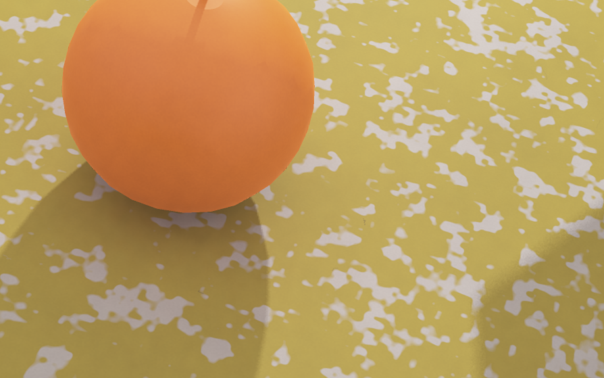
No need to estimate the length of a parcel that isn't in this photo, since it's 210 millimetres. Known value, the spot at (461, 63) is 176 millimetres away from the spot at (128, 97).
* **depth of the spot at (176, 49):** 390 millimetres
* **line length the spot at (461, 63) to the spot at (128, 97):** 176 millimetres
